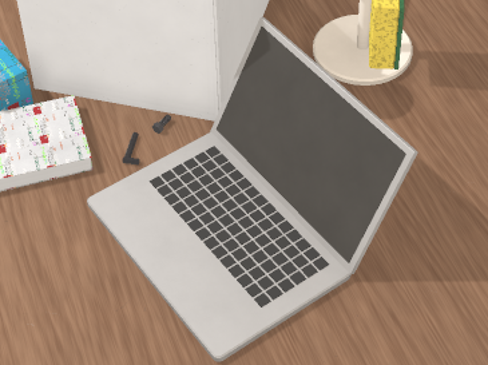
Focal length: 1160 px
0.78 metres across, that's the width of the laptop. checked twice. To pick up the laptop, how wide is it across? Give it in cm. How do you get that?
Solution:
Actual span ≈ 78.0 cm, as given
No estimate is needed, so the answer is 78.0 cm.
